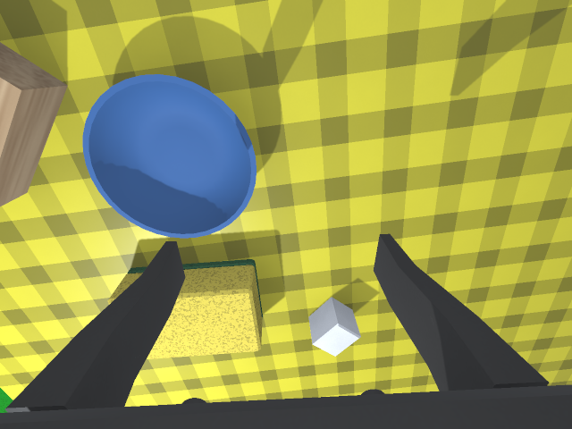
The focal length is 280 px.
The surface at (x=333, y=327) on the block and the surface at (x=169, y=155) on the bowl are 0.165 m apart.
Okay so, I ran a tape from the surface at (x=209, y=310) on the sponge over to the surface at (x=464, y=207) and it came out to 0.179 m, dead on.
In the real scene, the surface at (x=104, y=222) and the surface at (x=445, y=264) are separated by 0.24 m, point to point.
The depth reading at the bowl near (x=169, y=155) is 0.161 m.
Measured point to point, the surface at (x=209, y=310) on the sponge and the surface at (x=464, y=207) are 0.179 m apart.
